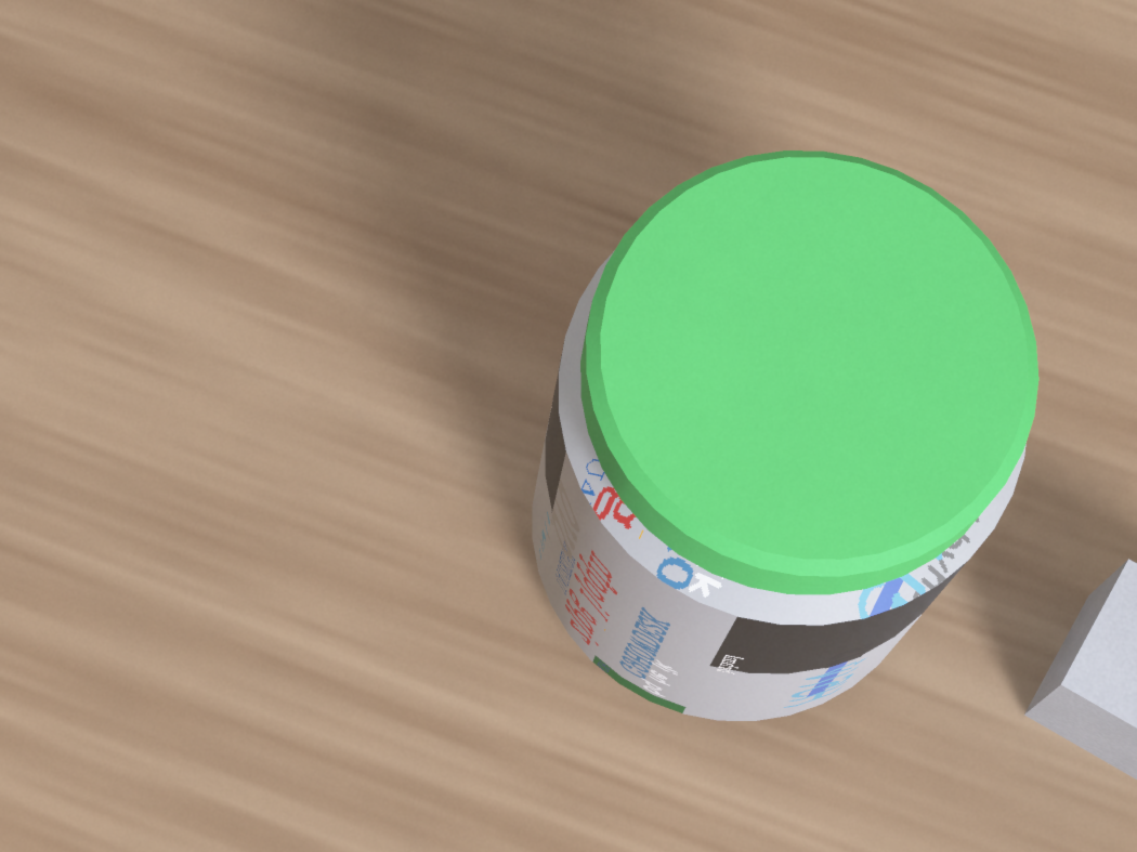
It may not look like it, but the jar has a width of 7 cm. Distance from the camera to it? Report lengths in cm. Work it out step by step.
True span = 7.0 cm (as stated)
Opposite edges: (591, 281), (949, 580)
Apparent span = √((949 − 591)² + (580 − 281)²) = 466 px
Focal length ≈ 2510 px
Depth = focal length × true span / apparent span = 2510 × 7.0 / 466 = 37.7 cm
